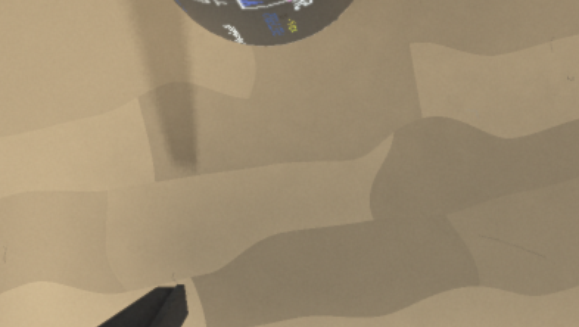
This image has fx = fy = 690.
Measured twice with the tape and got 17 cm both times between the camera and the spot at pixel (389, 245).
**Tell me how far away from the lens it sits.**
17 cm

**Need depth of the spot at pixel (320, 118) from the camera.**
17.4 cm

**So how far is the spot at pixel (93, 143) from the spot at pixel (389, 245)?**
7.8 cm

